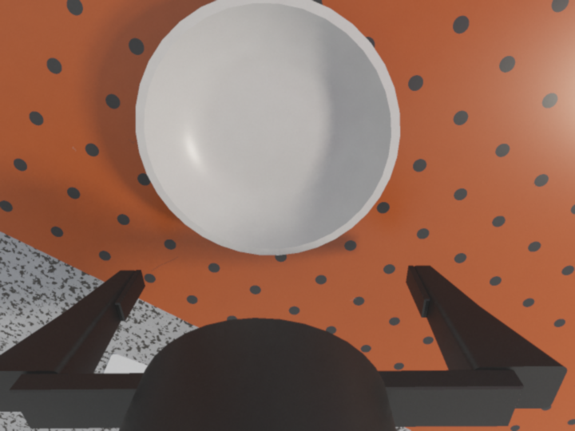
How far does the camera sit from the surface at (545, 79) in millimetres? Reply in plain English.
Its depth is about 139 mm.

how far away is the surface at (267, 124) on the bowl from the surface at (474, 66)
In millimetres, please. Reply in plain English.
Estimated: 81 mm.

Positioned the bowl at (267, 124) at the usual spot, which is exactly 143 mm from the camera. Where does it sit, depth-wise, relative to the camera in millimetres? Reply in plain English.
Depth: 143 mm.

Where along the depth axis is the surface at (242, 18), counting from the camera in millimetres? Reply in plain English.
117 mm from the camera.

